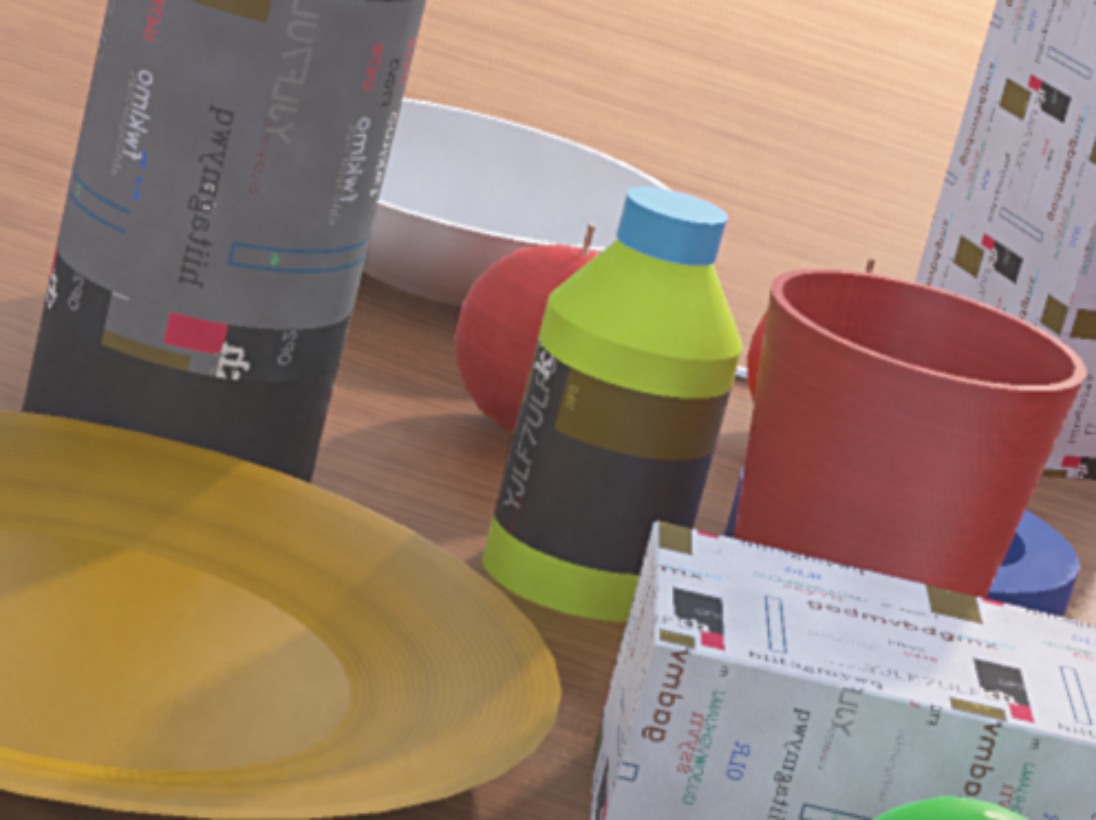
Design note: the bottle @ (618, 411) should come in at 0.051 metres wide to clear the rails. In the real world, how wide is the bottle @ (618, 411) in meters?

Just about 0.057m.

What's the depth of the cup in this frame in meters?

It's 0.918m away.

